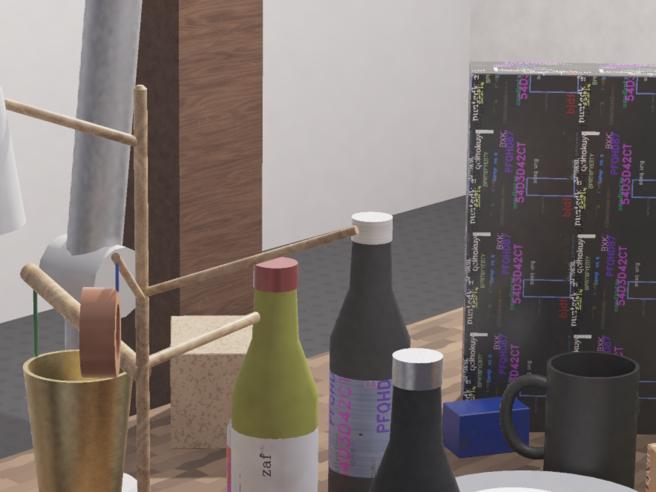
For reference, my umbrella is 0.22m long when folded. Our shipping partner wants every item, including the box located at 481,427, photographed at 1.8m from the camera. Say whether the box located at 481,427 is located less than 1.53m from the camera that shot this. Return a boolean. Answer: False
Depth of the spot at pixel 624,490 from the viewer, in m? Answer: 1.84m
